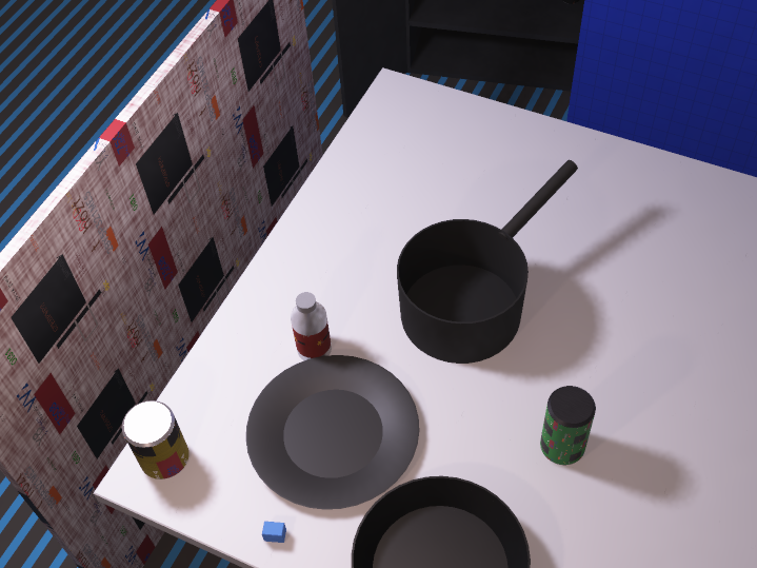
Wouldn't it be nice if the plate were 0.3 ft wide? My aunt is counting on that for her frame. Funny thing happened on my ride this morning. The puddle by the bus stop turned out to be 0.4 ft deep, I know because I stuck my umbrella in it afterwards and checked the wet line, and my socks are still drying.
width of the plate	0.8 ft.
